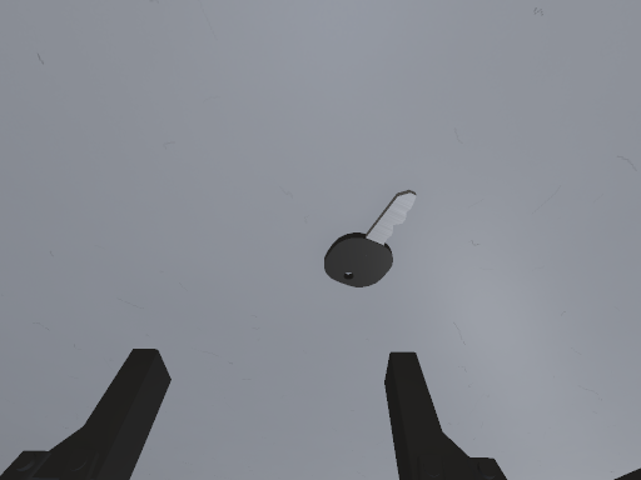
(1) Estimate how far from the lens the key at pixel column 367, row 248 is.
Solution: about 124 mm
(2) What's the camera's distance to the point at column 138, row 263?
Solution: about 136 mm
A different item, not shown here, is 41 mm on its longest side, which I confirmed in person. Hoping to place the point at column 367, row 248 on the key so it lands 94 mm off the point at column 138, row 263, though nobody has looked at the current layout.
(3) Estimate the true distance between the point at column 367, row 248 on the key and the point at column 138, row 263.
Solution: about 92 mm
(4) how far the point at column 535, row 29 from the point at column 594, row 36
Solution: about 15 mm
